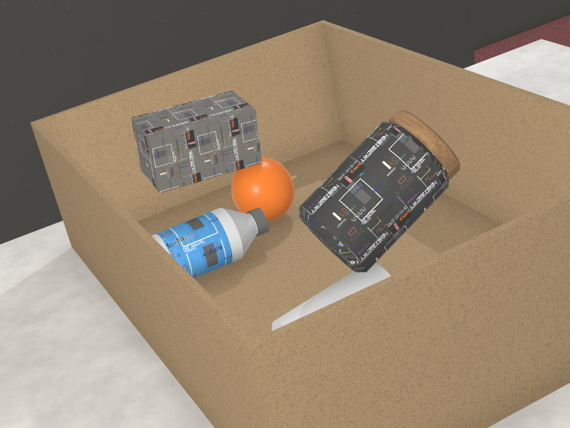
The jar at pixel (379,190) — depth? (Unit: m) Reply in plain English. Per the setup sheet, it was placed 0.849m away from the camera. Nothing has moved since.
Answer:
Depth: 0.849m.
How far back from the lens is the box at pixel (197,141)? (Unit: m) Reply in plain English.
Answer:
It's 1.117m away.
